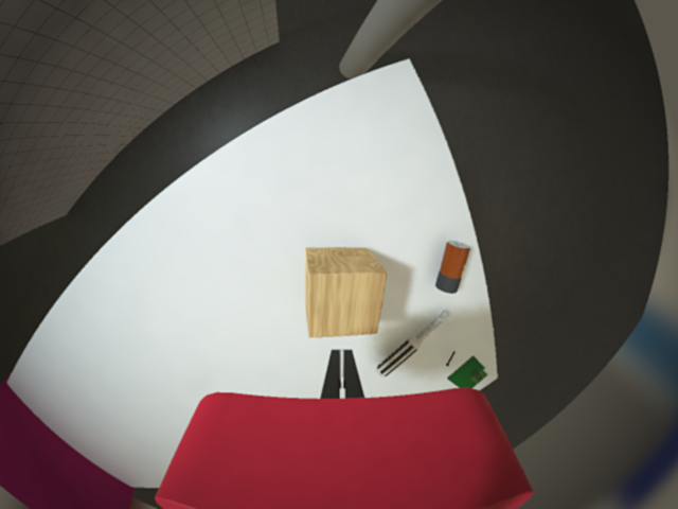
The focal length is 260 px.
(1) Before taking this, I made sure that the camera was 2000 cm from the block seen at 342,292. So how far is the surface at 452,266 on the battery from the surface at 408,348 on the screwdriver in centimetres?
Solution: 11.1 cm.
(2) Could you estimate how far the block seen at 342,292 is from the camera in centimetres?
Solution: I think there's been a mix-up: it looks like 19.5 cm, not 2000 cm.
